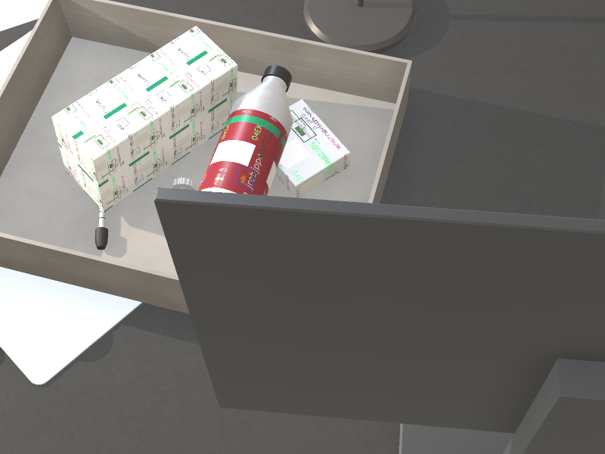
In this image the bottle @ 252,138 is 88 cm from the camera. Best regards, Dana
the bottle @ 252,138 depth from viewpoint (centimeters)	88
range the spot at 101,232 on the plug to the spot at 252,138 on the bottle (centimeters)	18
